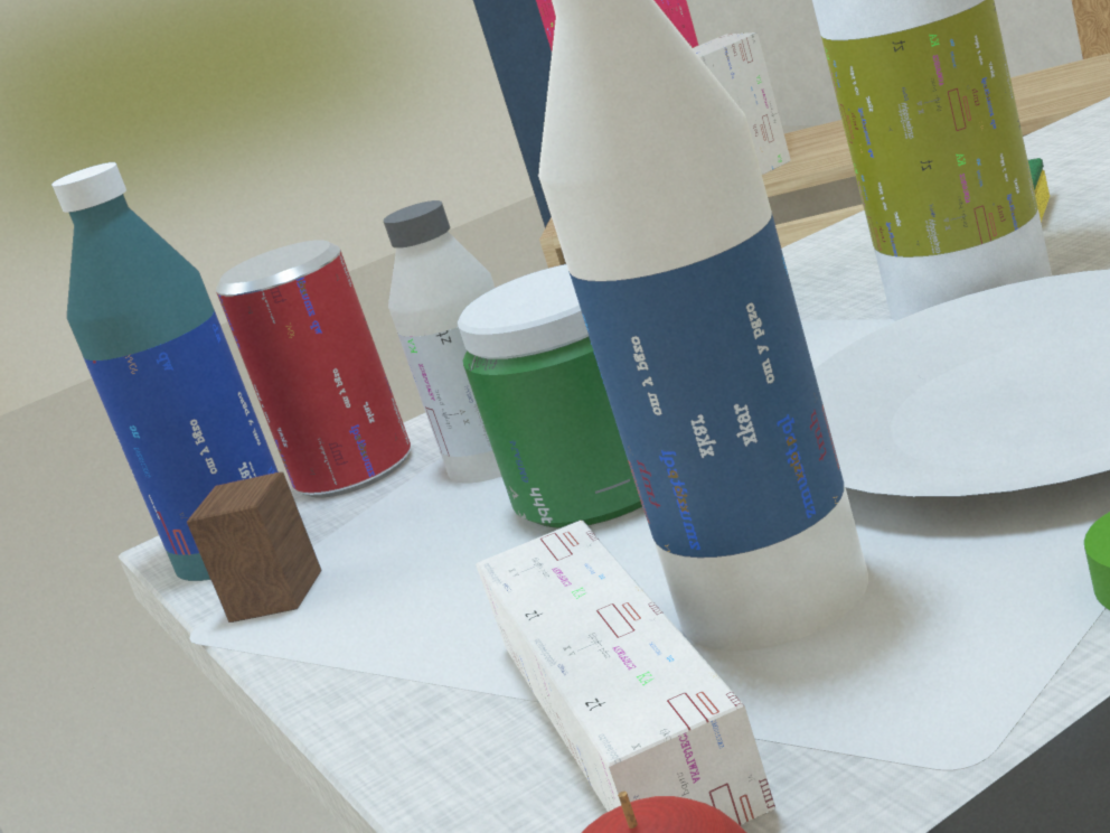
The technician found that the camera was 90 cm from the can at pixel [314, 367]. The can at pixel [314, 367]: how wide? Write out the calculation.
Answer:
Depth = 90.0 cm, as given
Opposite edges: (255, 392), (375, 347)
Apparent size = √((375 − 255)² + (392 − 347)²) = 128 px
Focal length ≈ 1750 px
True size = depth × apparent size / focal length = 90.0 × 128 / 1750 = 6.6 cm
